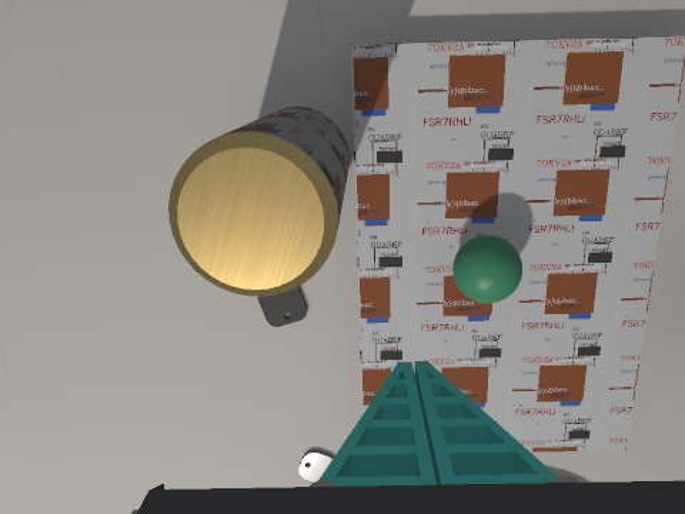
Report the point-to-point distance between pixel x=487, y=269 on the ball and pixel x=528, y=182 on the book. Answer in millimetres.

About 55 millimeters apart.

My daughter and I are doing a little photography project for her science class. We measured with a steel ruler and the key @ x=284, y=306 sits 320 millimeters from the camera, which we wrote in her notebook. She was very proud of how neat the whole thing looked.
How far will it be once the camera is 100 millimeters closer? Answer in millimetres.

That comes to 220 millimeters.

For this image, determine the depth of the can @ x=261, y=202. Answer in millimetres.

The depth is 167 millimeters.

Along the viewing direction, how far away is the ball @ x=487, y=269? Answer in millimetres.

The depth is 260 millimeters.

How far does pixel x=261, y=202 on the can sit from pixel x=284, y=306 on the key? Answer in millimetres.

I get 159 millimeters.

